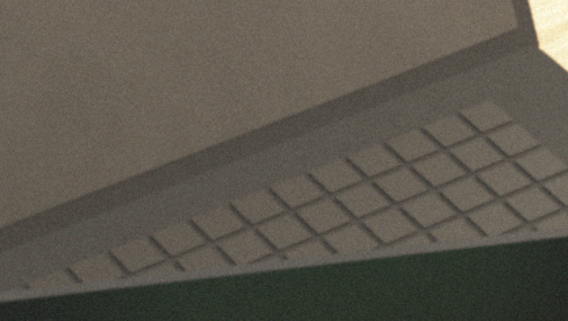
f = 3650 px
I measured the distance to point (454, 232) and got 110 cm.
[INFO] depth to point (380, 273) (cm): 84.6
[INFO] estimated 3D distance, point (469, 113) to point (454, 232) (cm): 6
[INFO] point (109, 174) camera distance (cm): 110.3
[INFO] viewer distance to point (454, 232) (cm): 110
